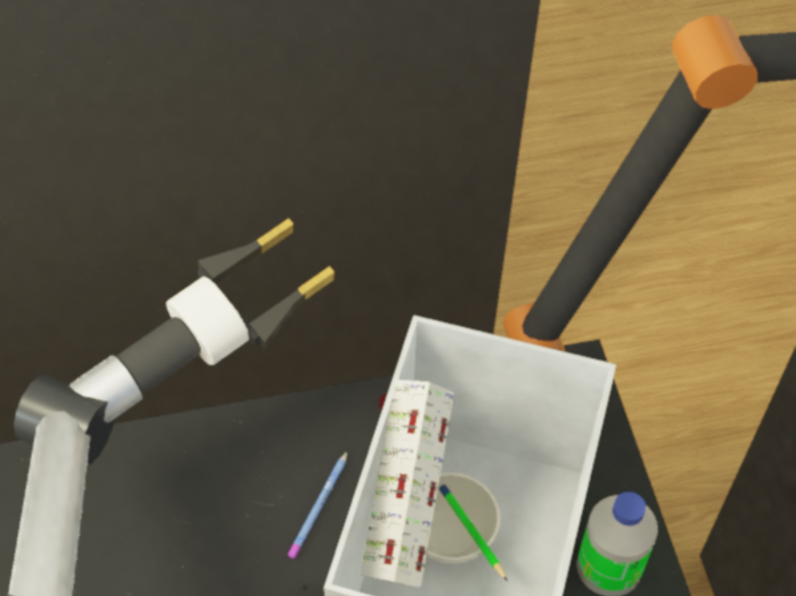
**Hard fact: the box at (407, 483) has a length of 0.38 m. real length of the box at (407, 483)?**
0.38 m

